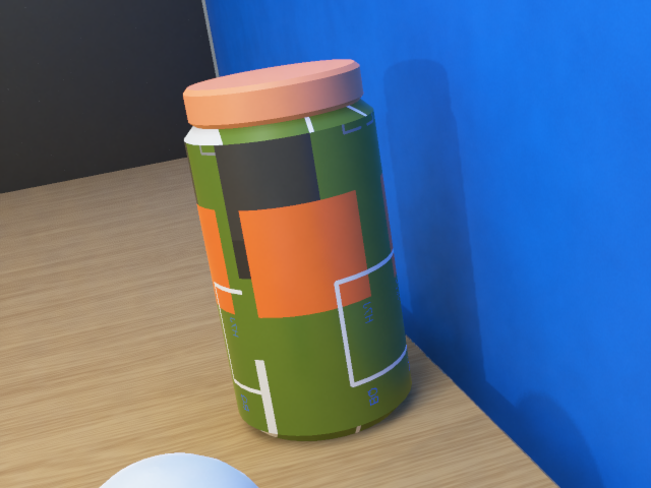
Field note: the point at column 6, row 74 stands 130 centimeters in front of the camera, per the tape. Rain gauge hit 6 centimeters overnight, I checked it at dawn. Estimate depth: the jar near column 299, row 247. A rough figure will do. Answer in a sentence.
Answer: The camera sees the jar near column 299, row 247 at a depth of 42 centimeters.
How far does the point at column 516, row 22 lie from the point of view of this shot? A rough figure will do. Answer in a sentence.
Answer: The range from the camera to the point at column 516, row 22 is 38 centimeters.
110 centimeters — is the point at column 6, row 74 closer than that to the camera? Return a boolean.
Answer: False
